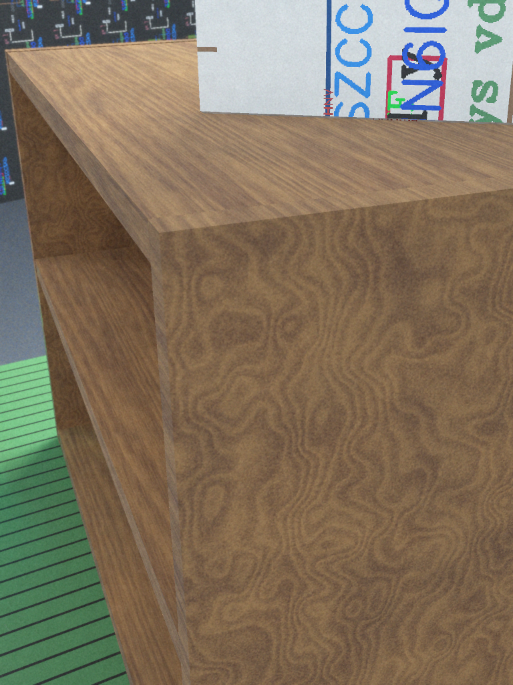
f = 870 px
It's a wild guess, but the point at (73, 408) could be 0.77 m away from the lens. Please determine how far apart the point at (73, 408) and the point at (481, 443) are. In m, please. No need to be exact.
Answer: 0.44 m
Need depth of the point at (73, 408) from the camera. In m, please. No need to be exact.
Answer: 0.65 m
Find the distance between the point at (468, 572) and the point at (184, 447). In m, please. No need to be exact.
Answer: 0.11 m
